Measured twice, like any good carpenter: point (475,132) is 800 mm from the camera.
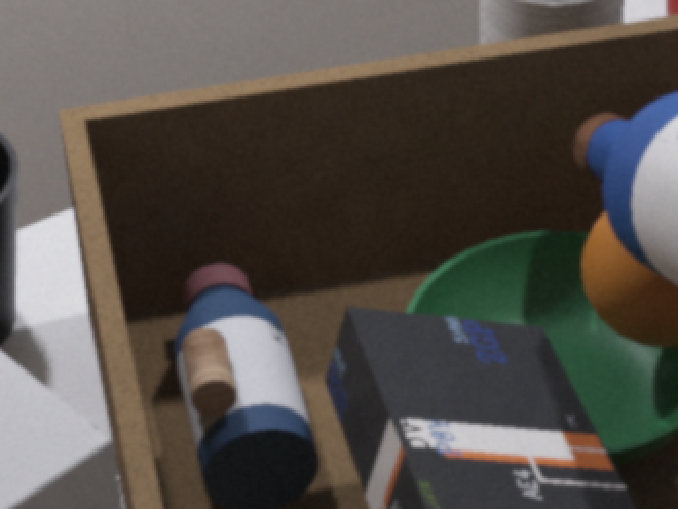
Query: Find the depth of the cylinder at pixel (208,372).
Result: 719 mm
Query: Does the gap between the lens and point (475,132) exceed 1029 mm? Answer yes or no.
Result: No
